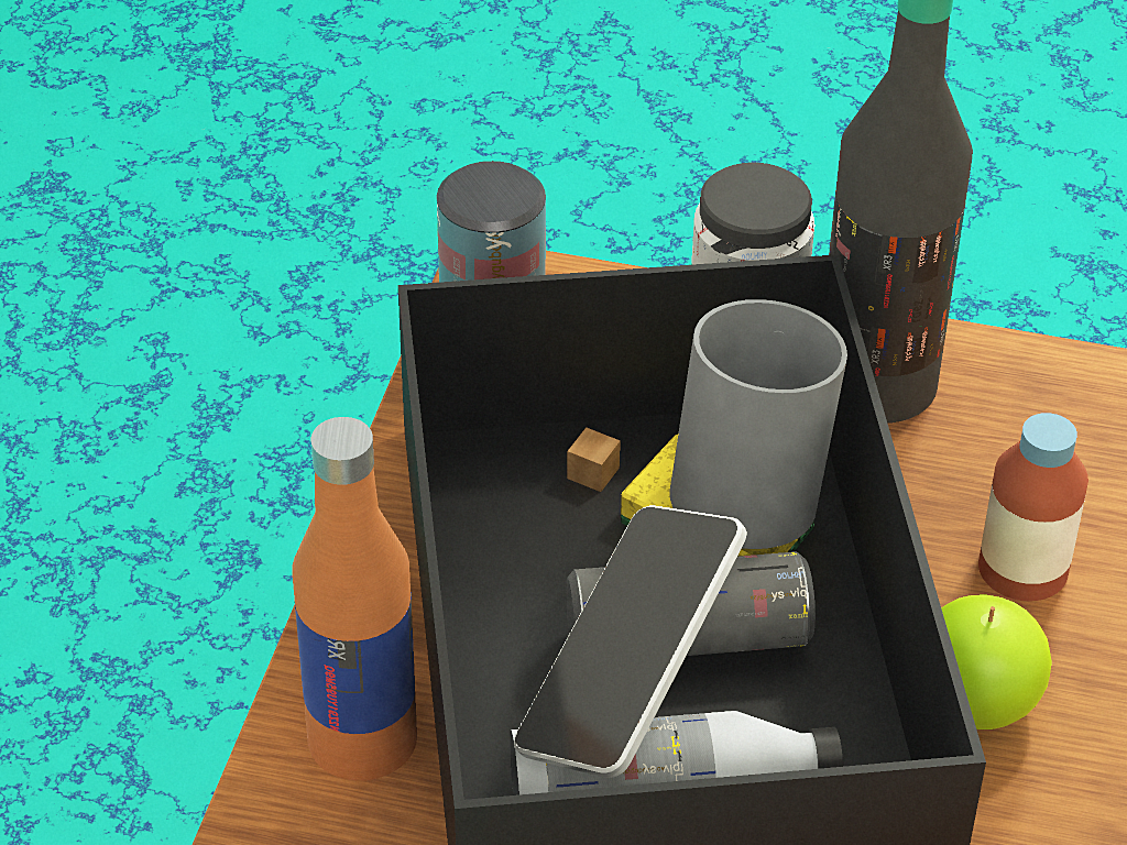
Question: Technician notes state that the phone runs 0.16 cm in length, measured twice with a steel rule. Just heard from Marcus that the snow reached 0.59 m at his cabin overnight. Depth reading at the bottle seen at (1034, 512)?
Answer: approximately 1.47 m

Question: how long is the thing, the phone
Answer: I think there's been a mix-up: it looks like 0.16 m, not 0.16 cm.

